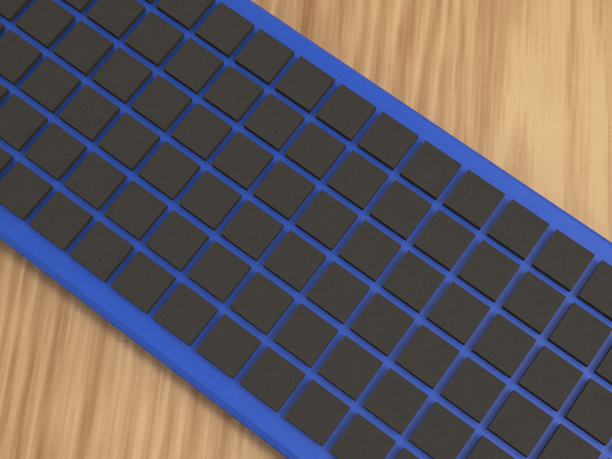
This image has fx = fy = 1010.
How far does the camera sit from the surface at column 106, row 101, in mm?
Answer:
Measured from the camera, the surface at column 106, row 101 is 374 millimeters away.
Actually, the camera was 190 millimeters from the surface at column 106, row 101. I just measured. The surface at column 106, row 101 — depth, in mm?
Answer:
In camera coordinates, the surface at column 106, row 101 has a depth of 190 millimeters.
